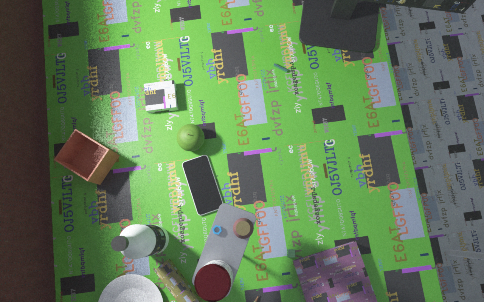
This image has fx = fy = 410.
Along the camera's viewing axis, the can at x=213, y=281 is 813 mm out.
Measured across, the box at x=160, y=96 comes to 88 mm.
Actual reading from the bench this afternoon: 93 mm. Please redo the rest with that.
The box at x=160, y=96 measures 93 mm across.
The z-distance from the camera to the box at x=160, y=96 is 1192 mm.
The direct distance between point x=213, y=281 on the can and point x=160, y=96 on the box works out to 576 mm.
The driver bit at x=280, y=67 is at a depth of 1226 mm.
